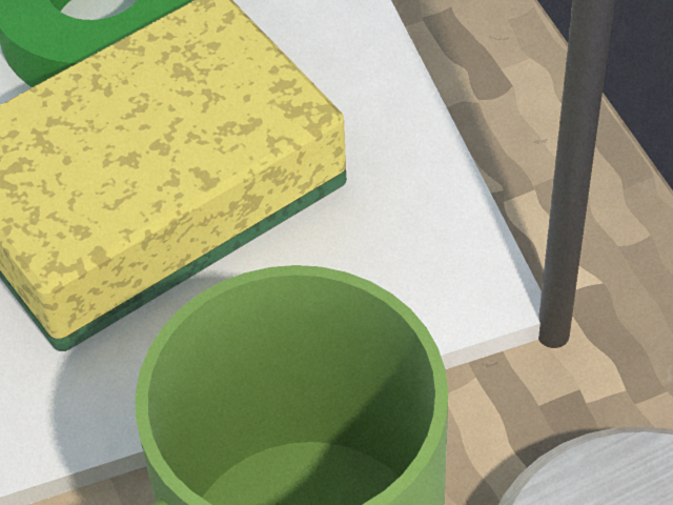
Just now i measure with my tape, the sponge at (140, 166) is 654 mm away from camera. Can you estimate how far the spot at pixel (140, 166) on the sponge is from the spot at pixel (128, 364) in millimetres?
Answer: I get 72 mm.
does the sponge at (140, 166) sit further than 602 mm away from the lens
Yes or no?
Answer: yes
